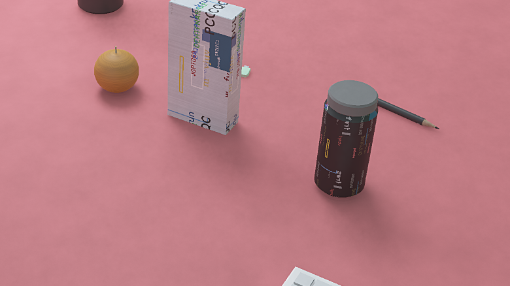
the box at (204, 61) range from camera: 1.05 metres
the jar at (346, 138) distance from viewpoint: 0.943 metres
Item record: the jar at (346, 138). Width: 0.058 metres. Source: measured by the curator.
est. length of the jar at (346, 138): 0.139 metres
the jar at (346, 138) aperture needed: 0.058 metres
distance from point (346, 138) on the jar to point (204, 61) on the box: 0.21 metres
